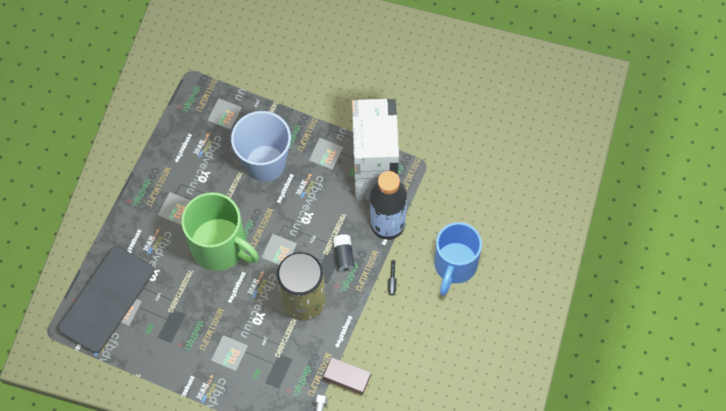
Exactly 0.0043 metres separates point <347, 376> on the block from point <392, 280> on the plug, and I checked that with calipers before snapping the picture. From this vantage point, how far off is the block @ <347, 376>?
2.06 metres or so.
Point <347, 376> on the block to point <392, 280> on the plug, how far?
That 0.0043 metres doesn't fit this picture. I'd estimate 0.16 metres.
